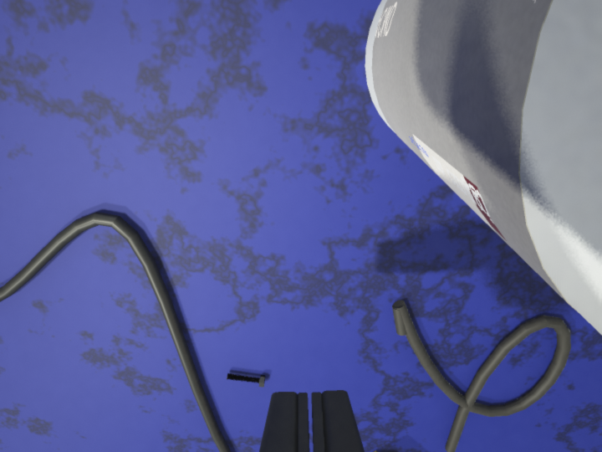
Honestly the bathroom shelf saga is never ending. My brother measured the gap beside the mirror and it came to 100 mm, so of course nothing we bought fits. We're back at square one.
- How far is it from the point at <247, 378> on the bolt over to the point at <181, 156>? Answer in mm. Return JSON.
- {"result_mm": 106}
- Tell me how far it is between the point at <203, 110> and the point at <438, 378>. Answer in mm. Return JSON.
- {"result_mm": 149}
